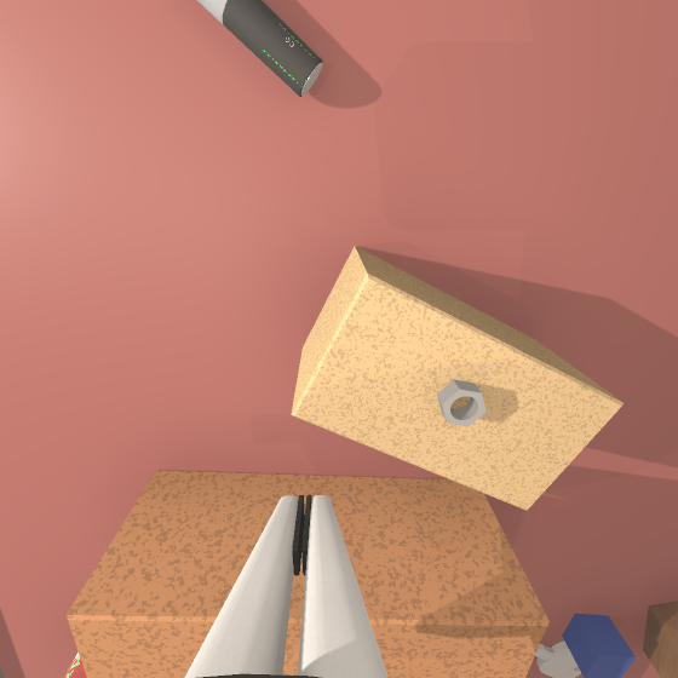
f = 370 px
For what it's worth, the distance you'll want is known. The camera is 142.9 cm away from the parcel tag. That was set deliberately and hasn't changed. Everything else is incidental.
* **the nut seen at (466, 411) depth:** 9.2 cm
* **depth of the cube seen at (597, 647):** 18.4 cm
